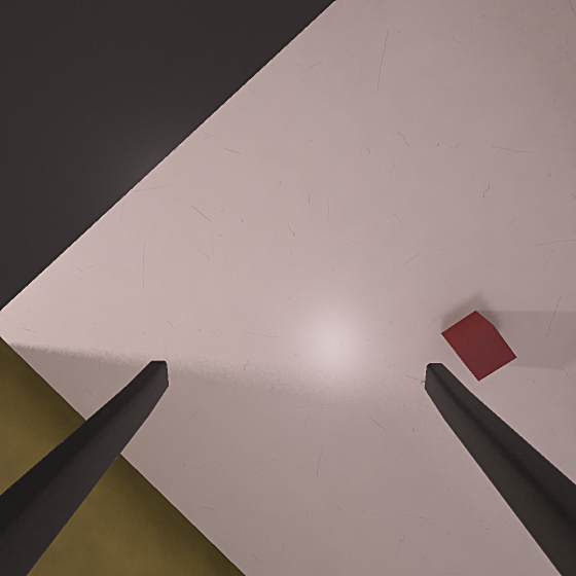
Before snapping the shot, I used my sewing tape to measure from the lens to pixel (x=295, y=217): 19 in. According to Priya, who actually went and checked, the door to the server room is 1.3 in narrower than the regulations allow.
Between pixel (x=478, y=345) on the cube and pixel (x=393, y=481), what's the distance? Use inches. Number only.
10.1

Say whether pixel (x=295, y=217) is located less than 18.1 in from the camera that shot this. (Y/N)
N

